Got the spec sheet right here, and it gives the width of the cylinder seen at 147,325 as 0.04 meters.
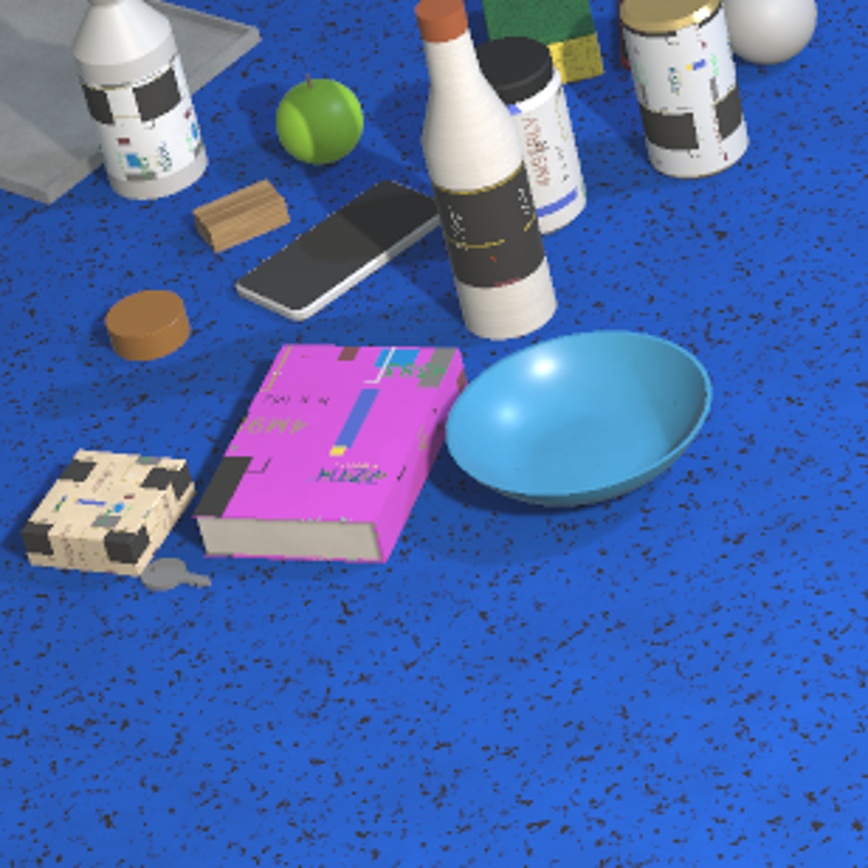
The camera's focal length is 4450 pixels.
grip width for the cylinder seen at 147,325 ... 0.04 meters.
